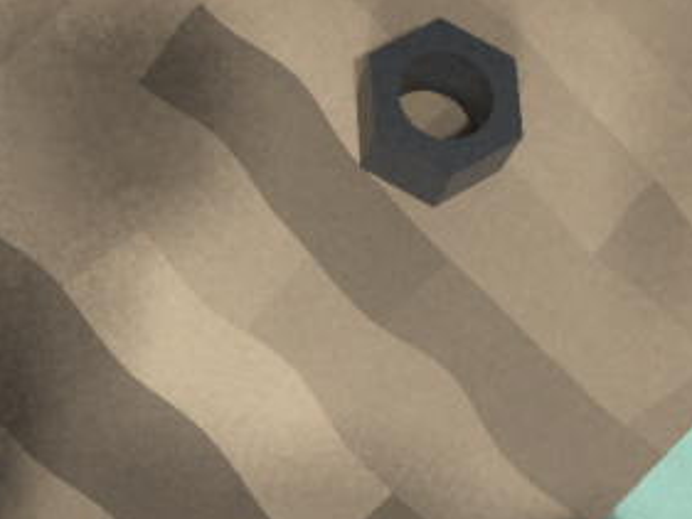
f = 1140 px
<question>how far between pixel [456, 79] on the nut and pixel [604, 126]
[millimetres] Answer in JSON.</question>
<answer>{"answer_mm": 30}</answer>
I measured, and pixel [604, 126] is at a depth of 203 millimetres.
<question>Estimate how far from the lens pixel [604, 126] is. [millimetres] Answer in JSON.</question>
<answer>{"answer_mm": 203}</answer>
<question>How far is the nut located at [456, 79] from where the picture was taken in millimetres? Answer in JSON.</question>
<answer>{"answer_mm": 194}</answer>
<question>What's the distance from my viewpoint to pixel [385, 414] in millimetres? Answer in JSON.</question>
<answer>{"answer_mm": 178}</answer>
